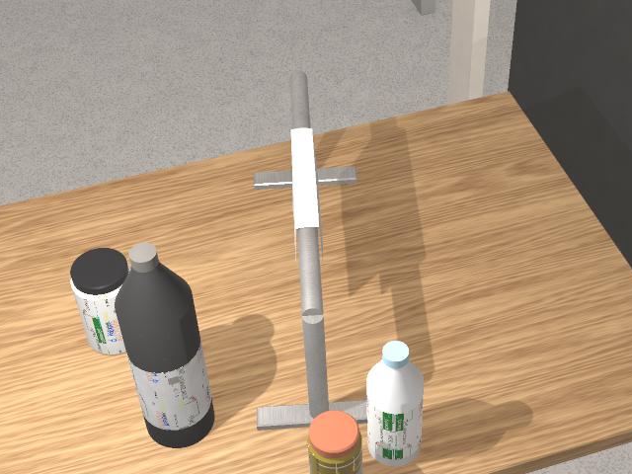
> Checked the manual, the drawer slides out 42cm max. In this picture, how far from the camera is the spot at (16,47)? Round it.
352cm.
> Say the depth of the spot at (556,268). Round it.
156cm.
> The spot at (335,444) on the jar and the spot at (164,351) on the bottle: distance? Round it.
22cm.
